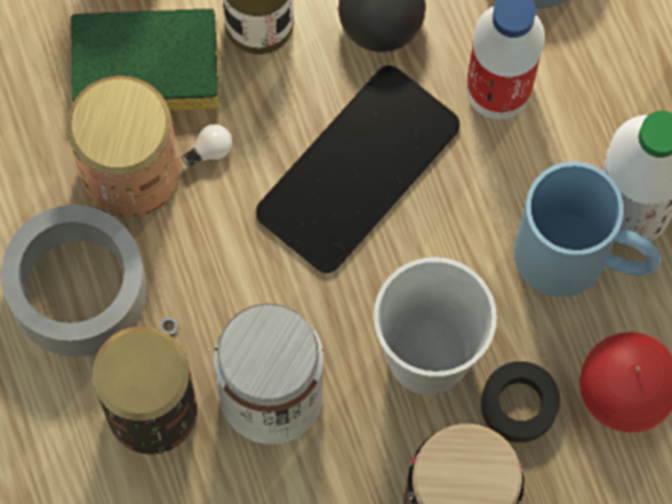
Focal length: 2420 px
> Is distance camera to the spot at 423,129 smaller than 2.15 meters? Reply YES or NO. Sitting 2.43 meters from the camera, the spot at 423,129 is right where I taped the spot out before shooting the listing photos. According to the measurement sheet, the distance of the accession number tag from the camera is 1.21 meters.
NO
